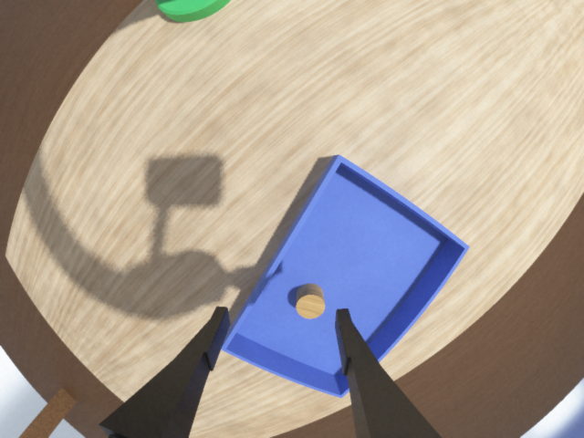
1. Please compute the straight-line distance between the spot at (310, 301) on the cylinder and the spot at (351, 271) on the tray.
50 millimeters
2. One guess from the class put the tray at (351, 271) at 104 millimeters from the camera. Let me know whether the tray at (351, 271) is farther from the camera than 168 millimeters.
yes
